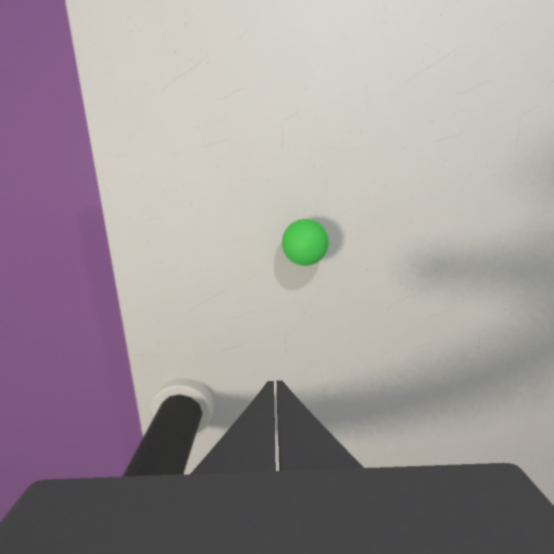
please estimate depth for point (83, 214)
1.005 m
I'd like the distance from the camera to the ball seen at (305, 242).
0.349 m
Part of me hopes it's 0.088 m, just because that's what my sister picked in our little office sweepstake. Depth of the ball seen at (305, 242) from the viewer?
0.349 m
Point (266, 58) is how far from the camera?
0.347 m
